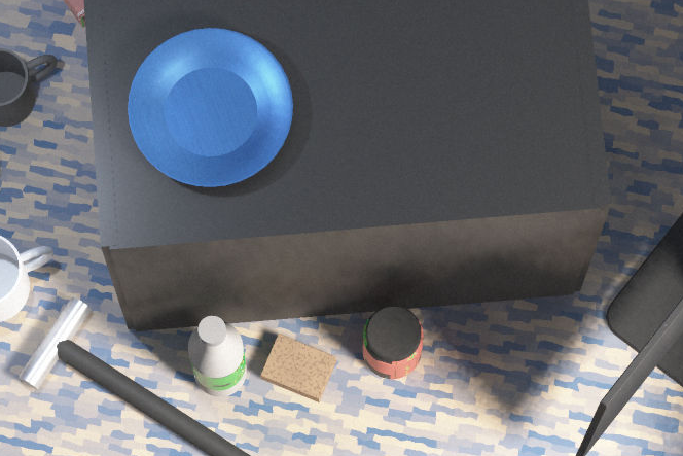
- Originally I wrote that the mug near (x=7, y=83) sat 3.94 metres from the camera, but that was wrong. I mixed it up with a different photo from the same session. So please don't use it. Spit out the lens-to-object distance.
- Approx. 3.53 metres
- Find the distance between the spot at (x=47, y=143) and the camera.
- Approx. 3.52 metres
